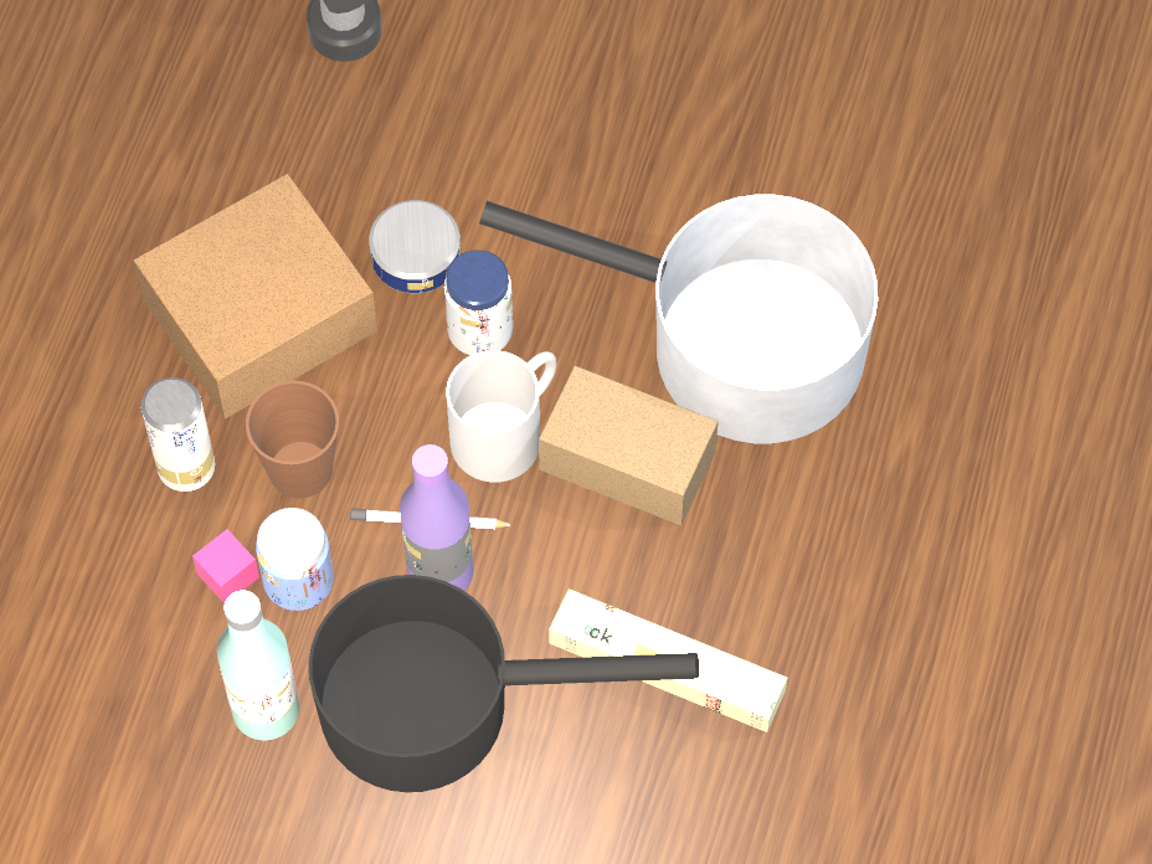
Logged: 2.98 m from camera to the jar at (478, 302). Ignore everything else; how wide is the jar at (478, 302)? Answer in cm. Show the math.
Depth ≈ 298.0 cm (your figure)
Endpoints: (446, 304), (512, 299)
Apparent size = √((512 − 446)² + (304 − 299)²) = 66 px
Focal length ≈ 3440 px
True size = depth × apparent size ÷ focal length = 298.0 × 66 ÷ 3440 = 5.7 cm
